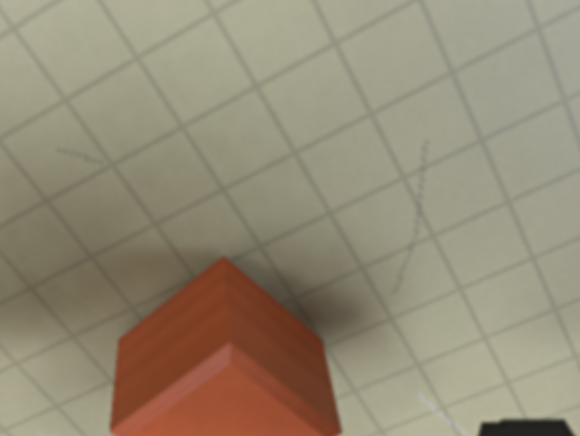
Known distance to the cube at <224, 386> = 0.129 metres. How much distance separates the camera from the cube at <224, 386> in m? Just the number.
0.129

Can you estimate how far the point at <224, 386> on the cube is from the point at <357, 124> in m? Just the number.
0.048

